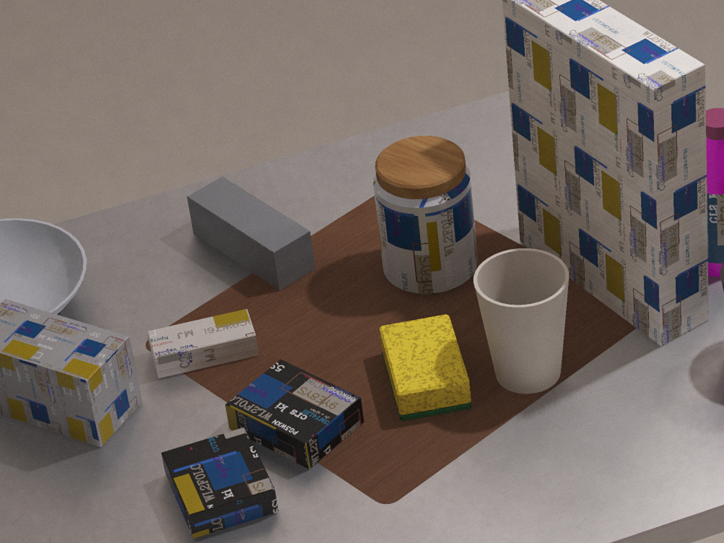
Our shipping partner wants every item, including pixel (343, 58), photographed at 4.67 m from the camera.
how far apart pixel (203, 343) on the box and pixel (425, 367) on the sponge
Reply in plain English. They're about 0.2 m apart.
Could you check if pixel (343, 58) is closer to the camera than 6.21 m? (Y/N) Y
